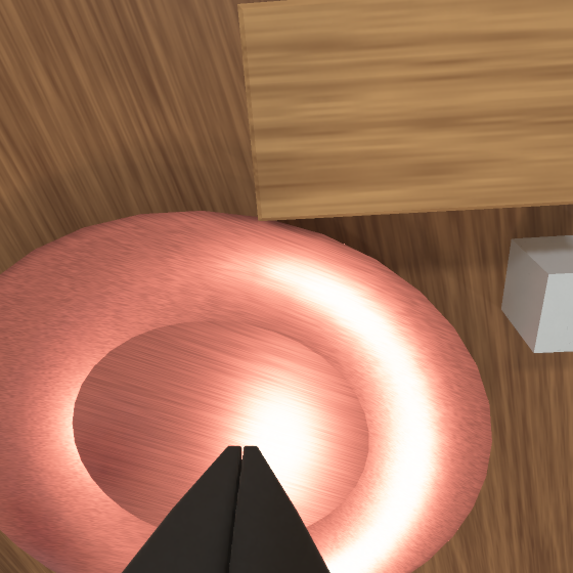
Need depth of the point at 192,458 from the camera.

25.9 centimeters

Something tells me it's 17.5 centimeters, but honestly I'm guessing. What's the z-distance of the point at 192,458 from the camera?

25.9 centimeters

